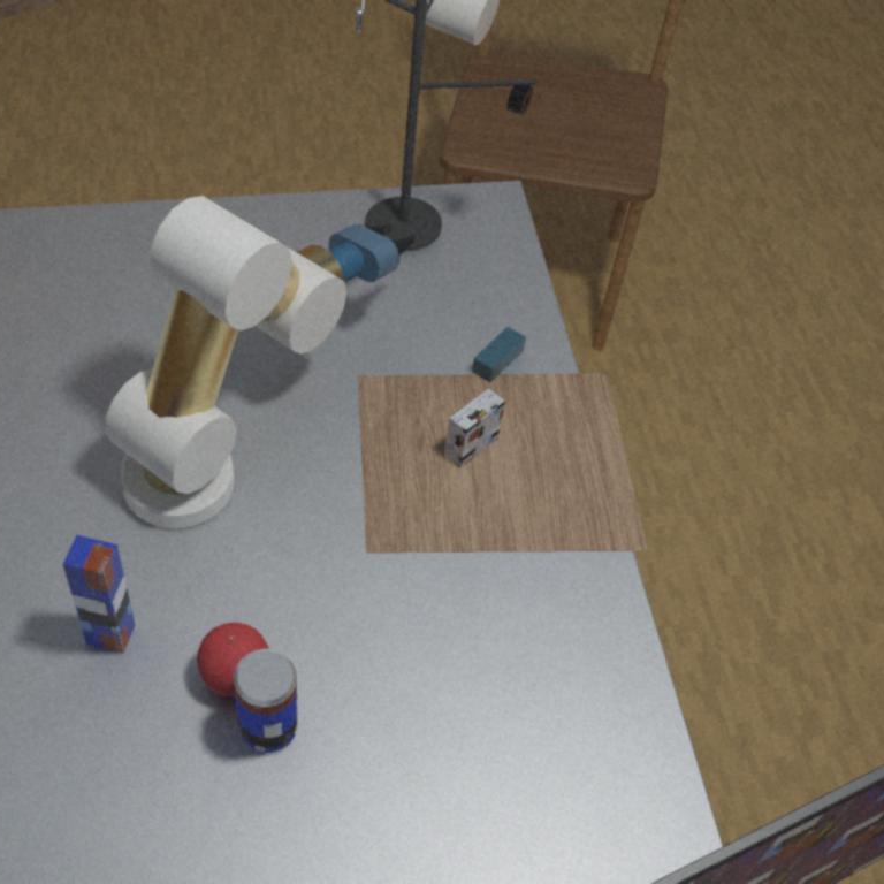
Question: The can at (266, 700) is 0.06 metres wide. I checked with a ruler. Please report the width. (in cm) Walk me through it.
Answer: Actual size = 6.0 cm (your figure)
So the width is 6.0 cm.
